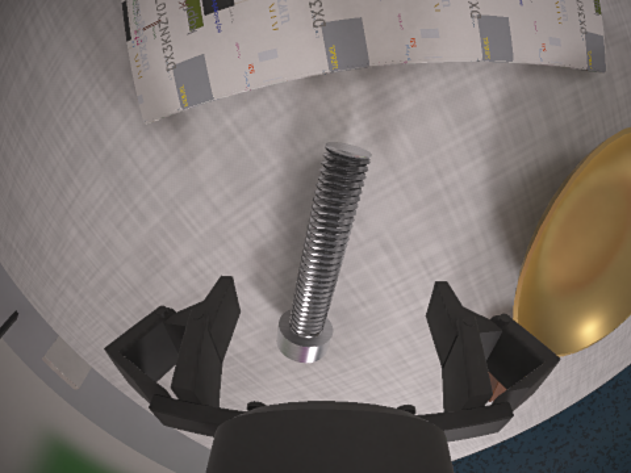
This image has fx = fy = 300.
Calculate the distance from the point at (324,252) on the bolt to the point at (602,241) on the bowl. 193 millimeters
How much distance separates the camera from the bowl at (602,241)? 137 millimeters
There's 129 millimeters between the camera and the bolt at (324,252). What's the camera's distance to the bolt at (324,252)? 129 millimeters
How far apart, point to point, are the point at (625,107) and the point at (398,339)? 219 millimeters
